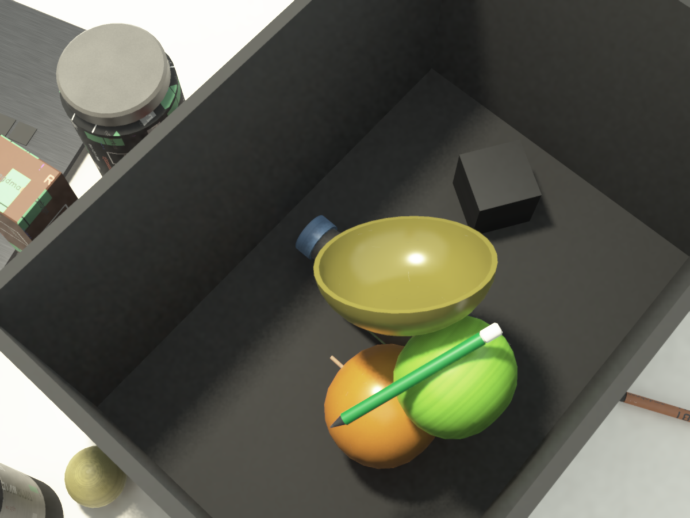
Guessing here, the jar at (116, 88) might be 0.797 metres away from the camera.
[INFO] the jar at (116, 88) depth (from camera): 0.591 metres
